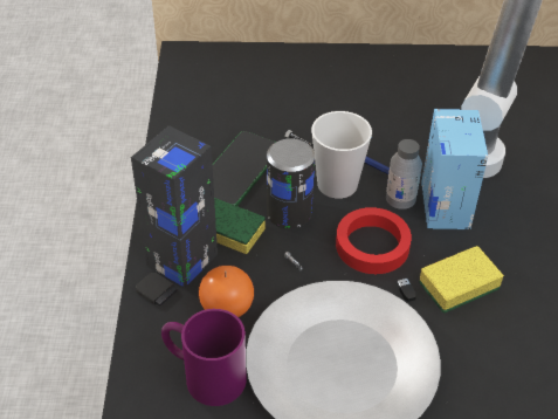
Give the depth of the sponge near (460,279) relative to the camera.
1170 mm or so.
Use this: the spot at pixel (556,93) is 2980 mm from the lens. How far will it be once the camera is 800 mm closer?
That would be 2180 mm.
